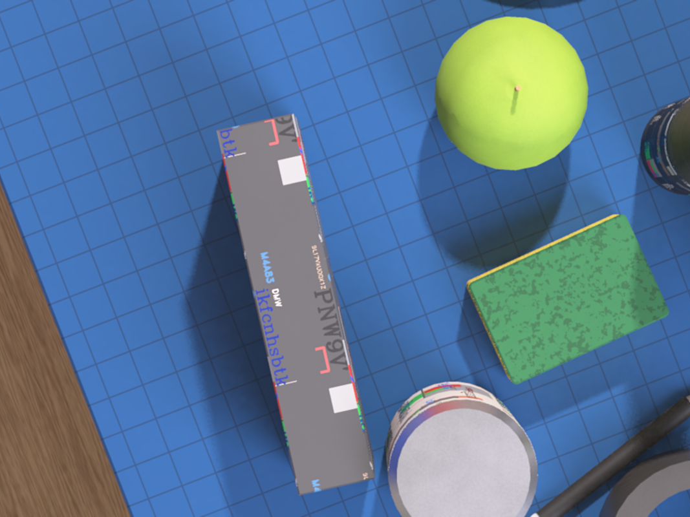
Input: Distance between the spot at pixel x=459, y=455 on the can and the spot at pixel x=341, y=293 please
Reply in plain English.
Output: Straight-line distance, the spot at pixel x=459, y=455 on the can to the spot at pixel x=341, y=293: 146mm.
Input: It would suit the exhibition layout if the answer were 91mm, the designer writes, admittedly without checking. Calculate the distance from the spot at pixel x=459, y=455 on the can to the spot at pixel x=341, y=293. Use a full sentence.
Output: The vector from the spot at pixel x=459, y=455 on the can to the spot at pixel x=341, y=293 has a length of 146mm.
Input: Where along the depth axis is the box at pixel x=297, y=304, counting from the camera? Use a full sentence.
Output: The camera sees the box at pixel x=297, y=304 at a depth of 957mm.
